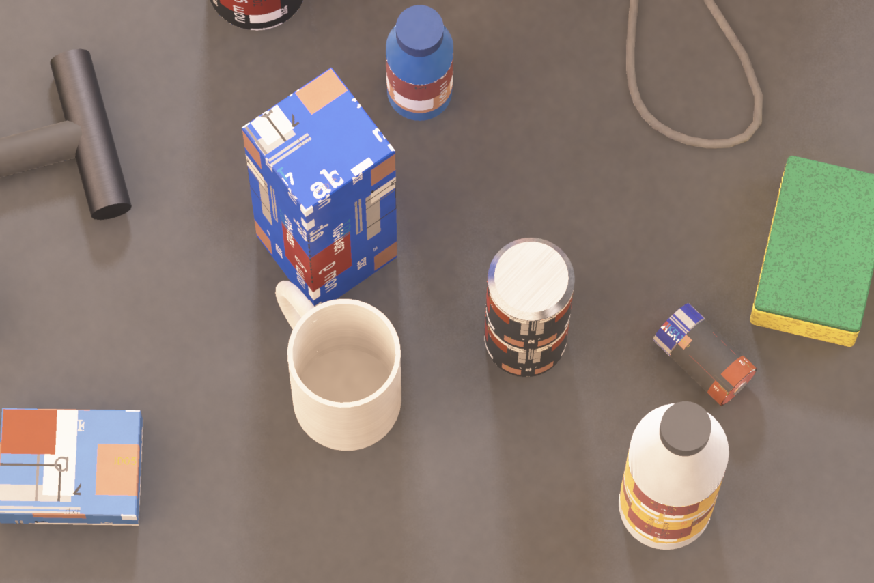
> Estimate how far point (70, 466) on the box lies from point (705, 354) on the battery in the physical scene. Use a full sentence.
Going straight from point (705, 354) on the battery to point (70, 466) on the box covers 0.41 m.
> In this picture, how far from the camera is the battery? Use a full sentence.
Along the camera's viewing axis, the battery is 2.36 m out.
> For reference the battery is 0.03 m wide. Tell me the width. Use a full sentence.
The battery measures 0.03 m across.
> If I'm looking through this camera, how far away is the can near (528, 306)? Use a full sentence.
The can near (528, 306) is at a depth of 2.12 m.
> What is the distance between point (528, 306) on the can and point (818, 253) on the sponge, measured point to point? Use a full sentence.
The 3D distance between point (528, 306) on the can and point (818, 253) on the sponge comes to 0.21 m.
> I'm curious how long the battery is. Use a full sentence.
Along its longest axis, the battery measures 0.06 m.
